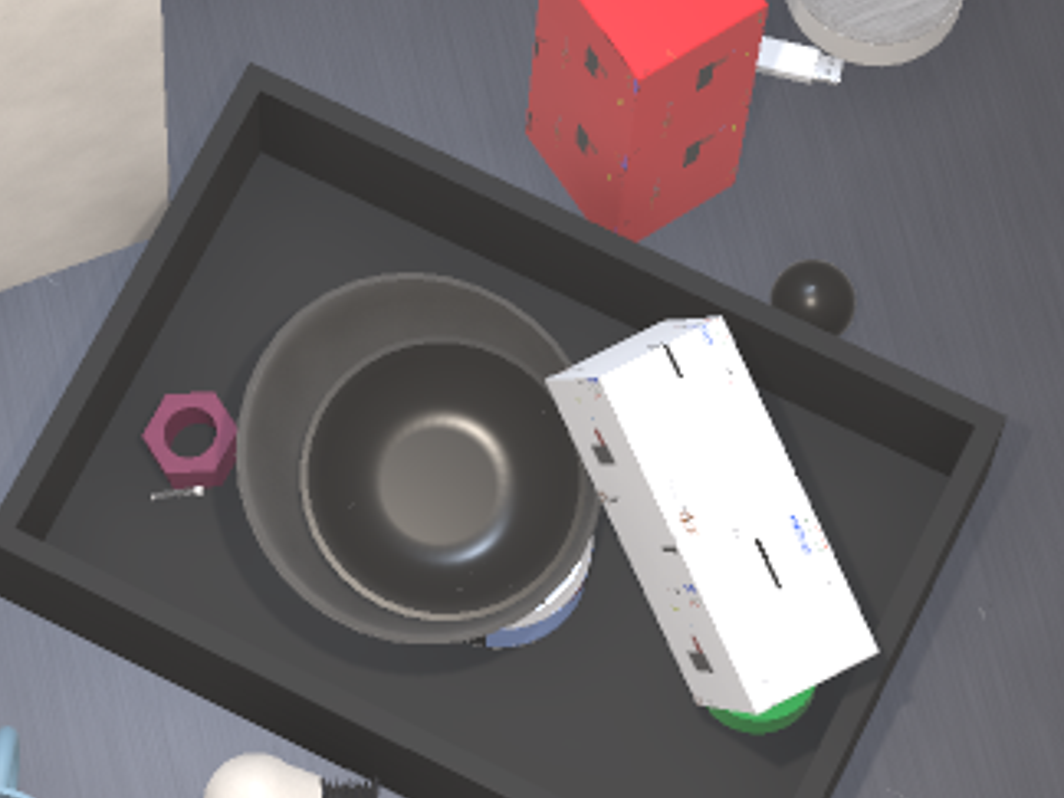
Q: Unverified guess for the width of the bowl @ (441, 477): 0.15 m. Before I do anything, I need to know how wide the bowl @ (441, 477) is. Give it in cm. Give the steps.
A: Depth ≈ 250.1 cm
Edge pixels: (317, 541), (564, 418)
Span in pixels = √((564 − 317)² + (541 − 418)²) = 276 px
Focal length ≈ 5610 px
True span = depth × span in pixels / focal length = 250.1 × 276 / 5610 = 12.3 cm
